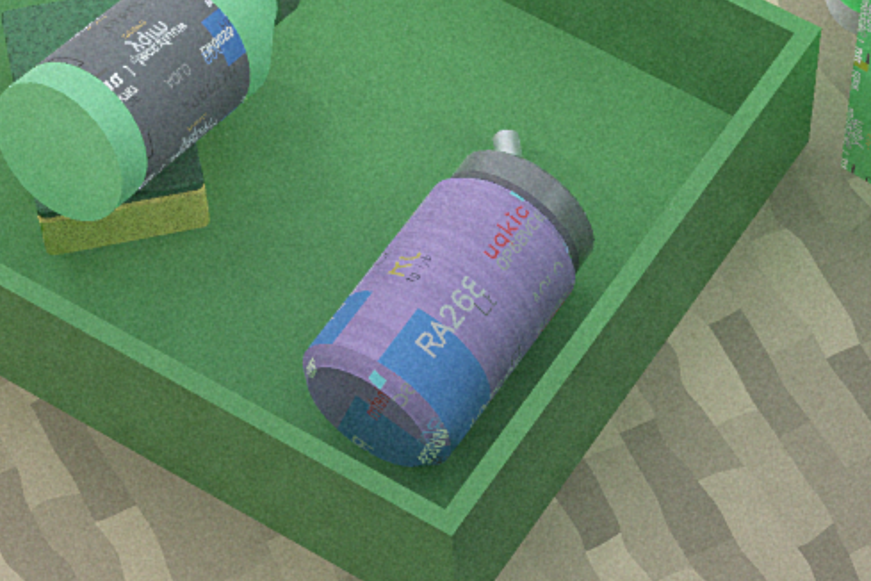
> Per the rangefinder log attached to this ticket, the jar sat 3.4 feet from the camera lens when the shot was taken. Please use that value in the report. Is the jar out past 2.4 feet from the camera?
Yes
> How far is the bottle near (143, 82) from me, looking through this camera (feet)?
About 3.4 feet
